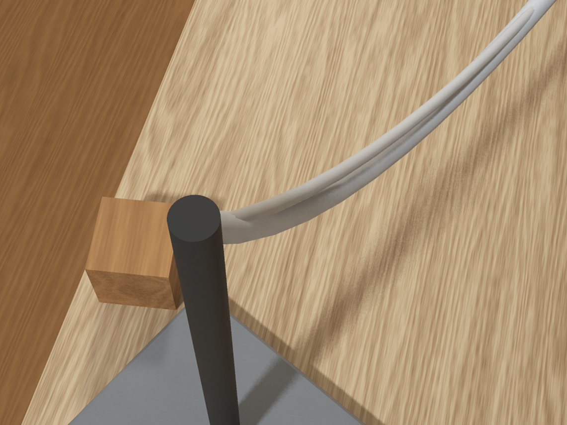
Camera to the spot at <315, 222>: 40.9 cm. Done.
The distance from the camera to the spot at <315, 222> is 40.9 cm.
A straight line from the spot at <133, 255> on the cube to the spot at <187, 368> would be 5.4 cm long.
